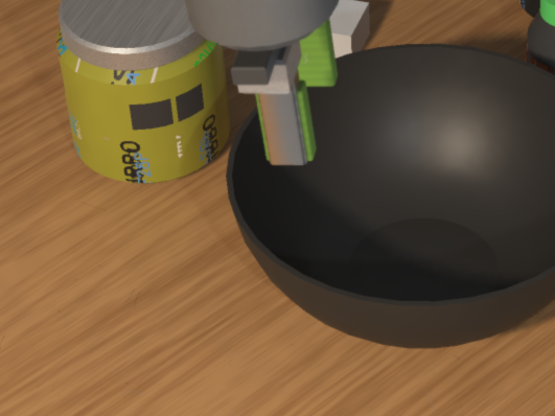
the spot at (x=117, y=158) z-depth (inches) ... 41.2
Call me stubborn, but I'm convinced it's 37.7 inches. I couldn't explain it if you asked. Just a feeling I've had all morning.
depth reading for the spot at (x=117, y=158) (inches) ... 41.2
